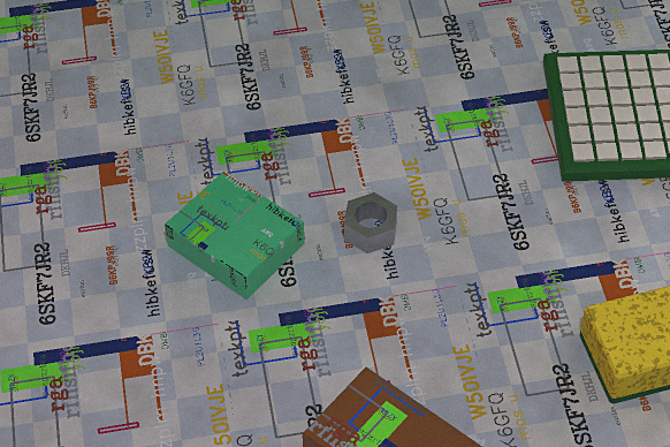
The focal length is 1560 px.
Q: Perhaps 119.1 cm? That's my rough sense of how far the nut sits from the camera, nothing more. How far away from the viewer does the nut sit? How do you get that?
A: True size ≈ 3.9 cm
Edges: (344, 222), (396, 222)
Size in pixels = 396 − 344 = 52 px
Depth = focal length × true size ÷ size in pixels = 1560 × 3.9 ÷ 52 = 117.0 cm
